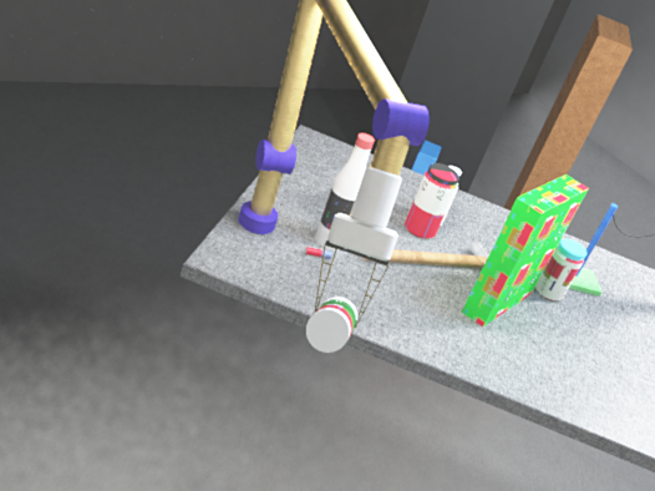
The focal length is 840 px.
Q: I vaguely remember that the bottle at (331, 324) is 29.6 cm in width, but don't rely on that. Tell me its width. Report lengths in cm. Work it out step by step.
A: Distance from the camera ≈ 111.3 cm
Edges: (317, 310), (346, 339)
Apparent size = √((346 - 317)² + (339 - 310)²) = 41 px
Actual size = distance from the camera × apparent size / focal length = 111.3 × 41 / 840 = 5.4 cm
